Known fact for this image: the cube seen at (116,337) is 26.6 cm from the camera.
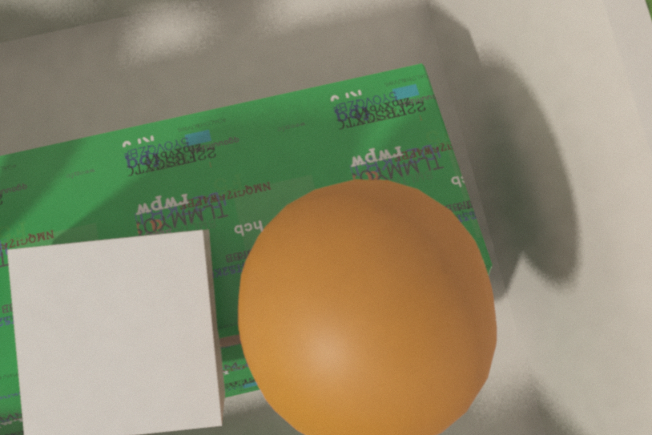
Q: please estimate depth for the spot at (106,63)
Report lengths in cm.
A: It's 41 cm away.
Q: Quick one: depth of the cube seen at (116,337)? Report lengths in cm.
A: 26.6 cm from the camera.
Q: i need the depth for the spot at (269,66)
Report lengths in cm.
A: The camera is 41.3 cm from the spot at (269,66).
